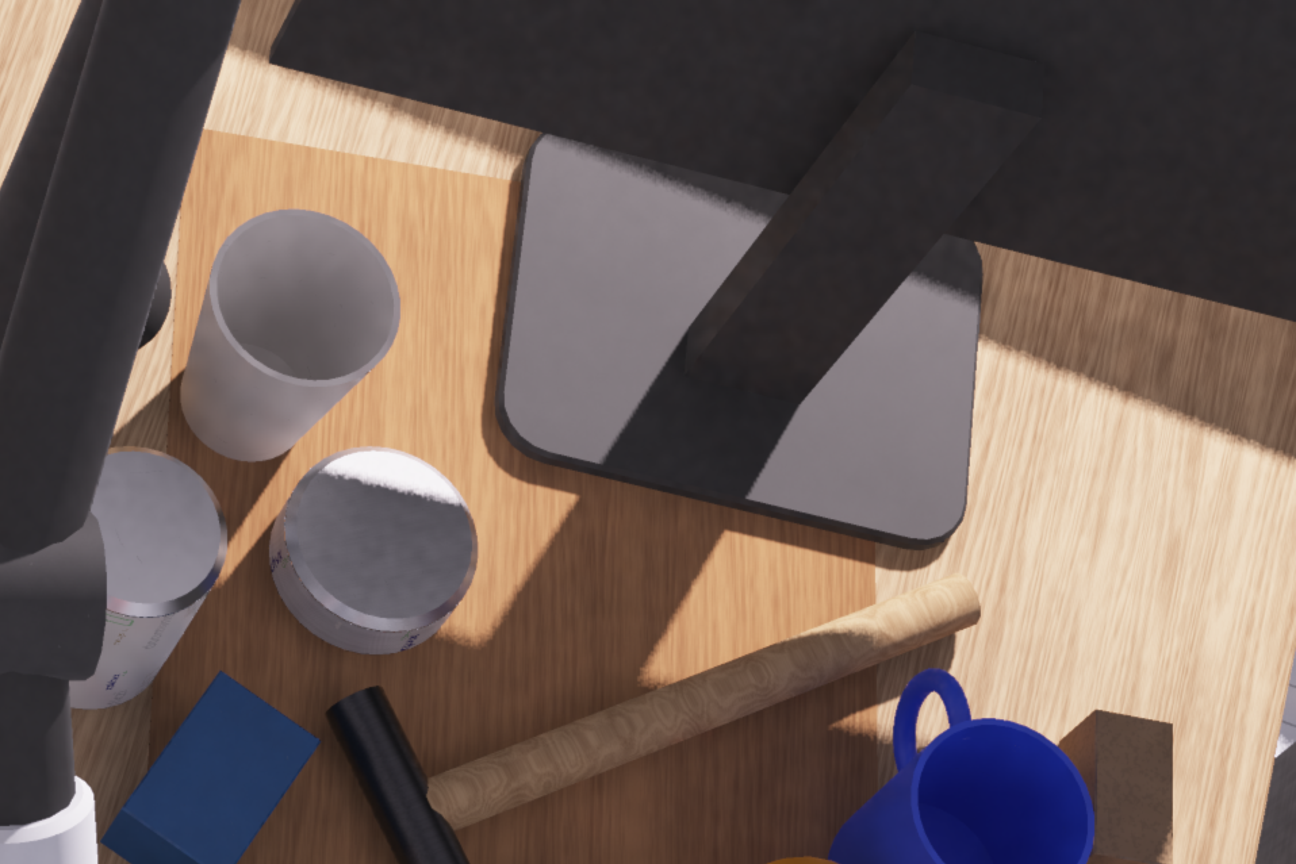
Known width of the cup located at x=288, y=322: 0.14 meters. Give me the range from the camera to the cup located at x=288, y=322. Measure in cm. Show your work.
Real size = 14.0 cm (from the question)
Edge pixels: (185, 417), (364, 238)
Size in the image = √((364 − 185)² + (417 − 238)²) = 253 px
Focal length ≈ 4630 px
Depth = focal length × real size / size in the image = 4630 × 14.0 / 253 = 256.2 cm
